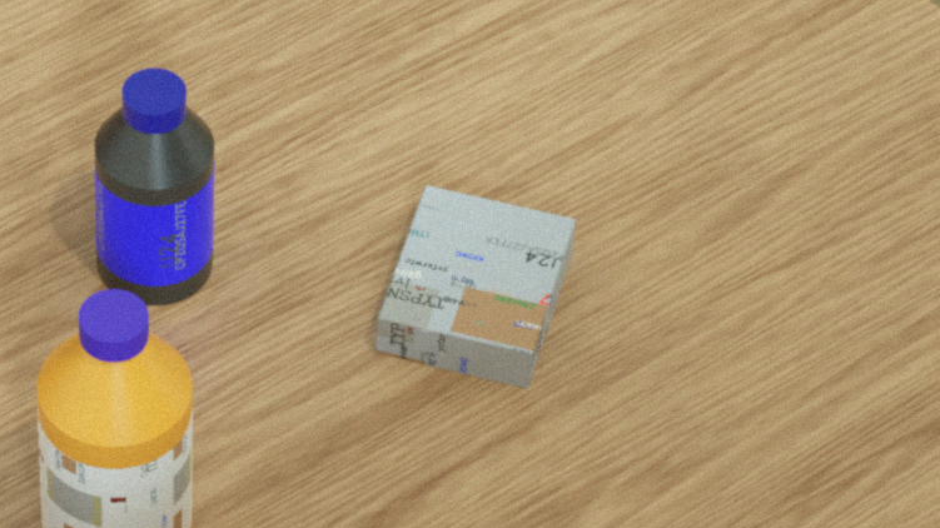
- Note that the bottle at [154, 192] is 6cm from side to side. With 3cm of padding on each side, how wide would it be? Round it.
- 12cm
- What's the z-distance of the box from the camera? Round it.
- 203cm
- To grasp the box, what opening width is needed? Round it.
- 8cm
